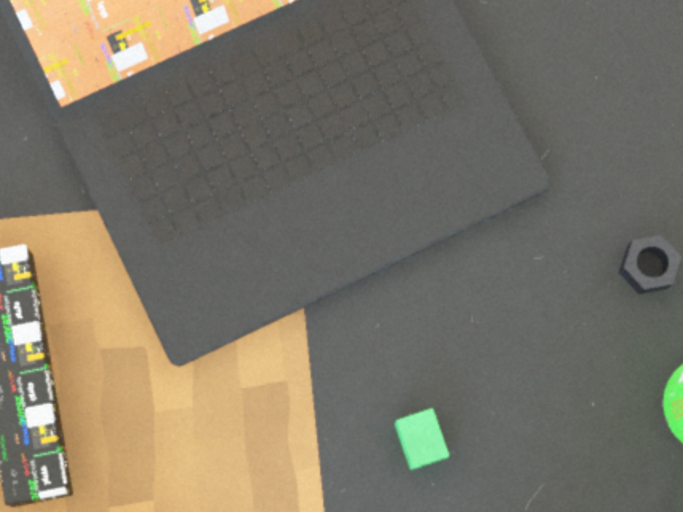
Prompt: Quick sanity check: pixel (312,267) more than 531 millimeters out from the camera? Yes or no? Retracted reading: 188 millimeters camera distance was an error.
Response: yes

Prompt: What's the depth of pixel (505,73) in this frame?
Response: 1212 millimeters

